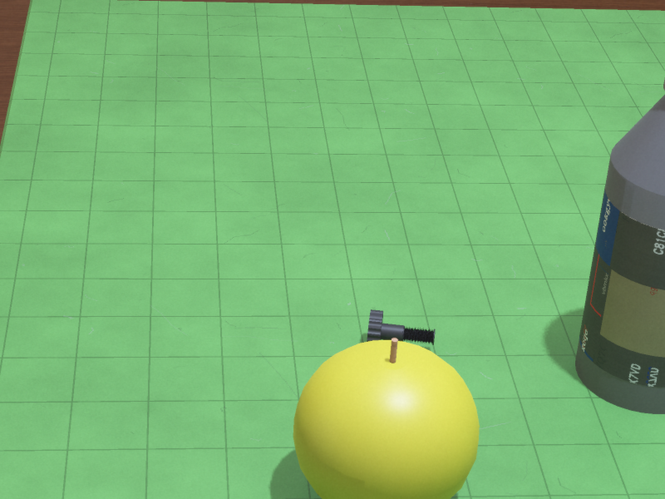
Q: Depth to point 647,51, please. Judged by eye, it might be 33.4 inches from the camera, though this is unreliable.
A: Estimated at 40.6 inches.
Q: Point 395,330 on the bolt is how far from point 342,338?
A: Roughly 1.1 inches in a straight line.
